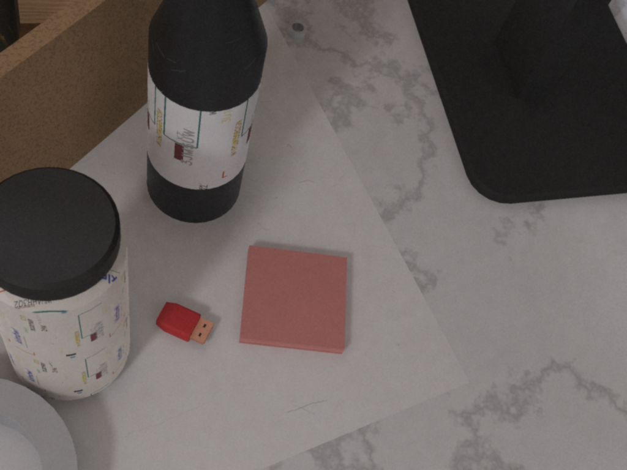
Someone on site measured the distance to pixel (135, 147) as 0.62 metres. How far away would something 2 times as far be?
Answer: Going by the figure you gave, it's 1.24 metres.
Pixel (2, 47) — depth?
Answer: 0.56 metres from the camera.
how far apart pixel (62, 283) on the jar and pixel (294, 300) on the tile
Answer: Straight line: 0.214 metres.
